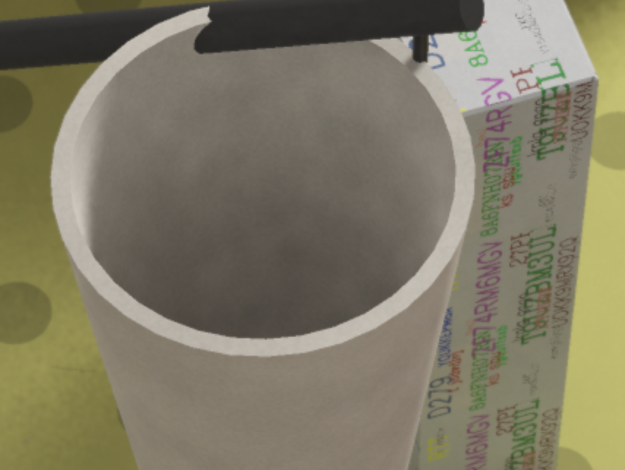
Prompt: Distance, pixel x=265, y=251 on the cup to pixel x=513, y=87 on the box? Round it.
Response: The distance from pixel x=265, y=251 on the cup to pixel x=513, y=87 on the box is 12 cm.

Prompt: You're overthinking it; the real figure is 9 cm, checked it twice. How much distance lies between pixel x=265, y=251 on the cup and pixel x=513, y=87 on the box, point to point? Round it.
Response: The Euclidean distance from pixel x=265, y=251 on the cup to pixel x=513, y=87 on the box measures 9 cm.

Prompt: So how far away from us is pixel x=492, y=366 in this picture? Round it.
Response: The distance between the lens and pixel x=492, y=366 is 60 cm.

